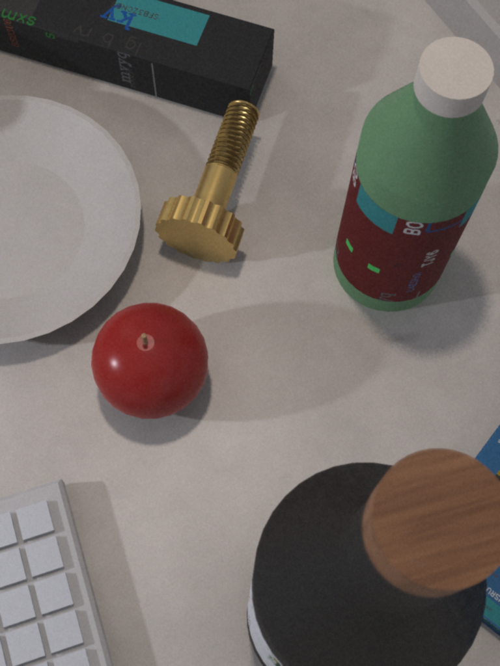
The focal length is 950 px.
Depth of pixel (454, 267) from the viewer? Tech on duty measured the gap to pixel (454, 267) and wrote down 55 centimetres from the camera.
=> The camera sees pixel (454, 267) at a depth of 55 centimetres.
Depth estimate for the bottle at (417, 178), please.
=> In camera coordinates, the bottle at (417, 178) has a depth of 41.2 centimetres.
